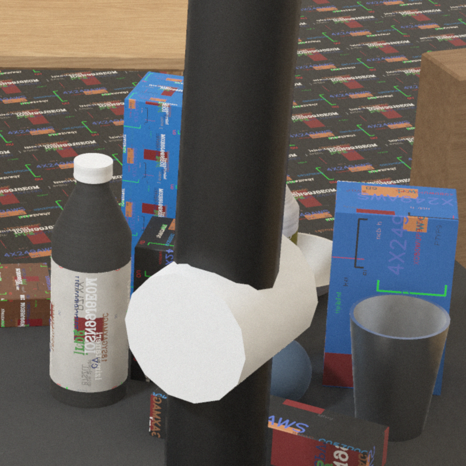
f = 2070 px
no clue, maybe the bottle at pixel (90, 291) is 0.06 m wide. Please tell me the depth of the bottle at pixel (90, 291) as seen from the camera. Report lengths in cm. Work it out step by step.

True span ~ 6.3 cm
Opposite edges: (50, 280), (130, 281)
Apparent span = sqrt((130 - 50)**2 + (281 - 280)**2) = 80 px
Depth = focal length * true span / apparent span = 2070 * 6.3 / 80 = 163.0 cm
